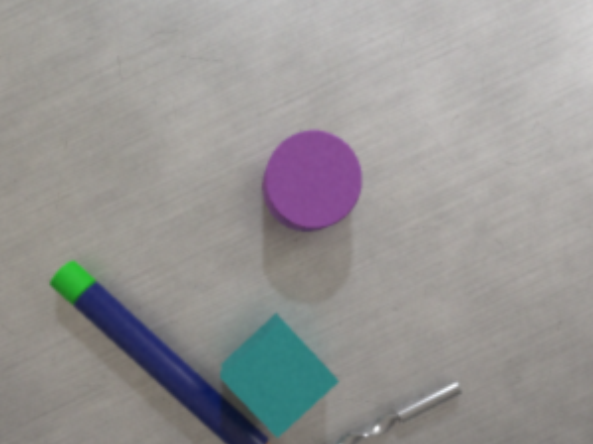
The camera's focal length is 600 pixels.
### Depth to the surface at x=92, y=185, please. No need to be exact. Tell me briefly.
Approximately 26 cm.

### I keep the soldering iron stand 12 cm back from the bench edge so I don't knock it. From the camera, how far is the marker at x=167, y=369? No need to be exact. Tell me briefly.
Depth: 24 cm.

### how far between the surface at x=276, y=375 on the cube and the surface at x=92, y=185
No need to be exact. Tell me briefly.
About 12 cm apart.

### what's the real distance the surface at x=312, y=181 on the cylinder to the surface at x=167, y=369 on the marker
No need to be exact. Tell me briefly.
approx 10 cm

